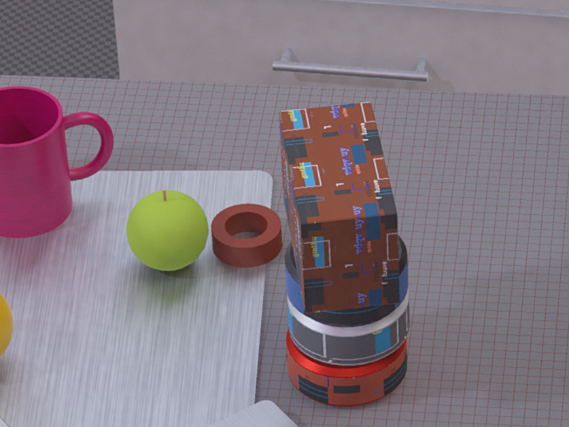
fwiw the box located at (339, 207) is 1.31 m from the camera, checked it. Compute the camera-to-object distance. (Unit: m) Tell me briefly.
The range from the camera to the box located at (339, 207) is 1.31 m.
